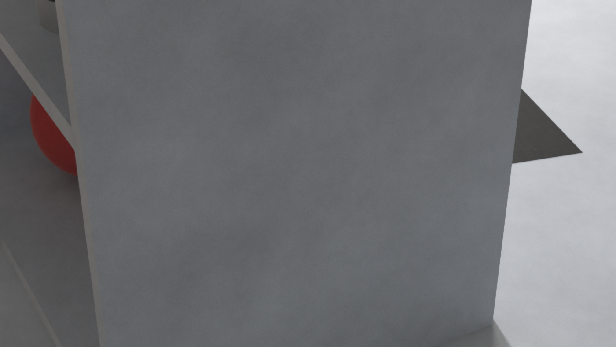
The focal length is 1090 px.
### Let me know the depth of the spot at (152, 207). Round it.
42 centimeters.

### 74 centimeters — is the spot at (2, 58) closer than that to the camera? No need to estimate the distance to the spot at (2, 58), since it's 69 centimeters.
Yes.

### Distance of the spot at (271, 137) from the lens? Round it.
44 centimeters.

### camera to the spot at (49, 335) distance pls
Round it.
56 centimeters.

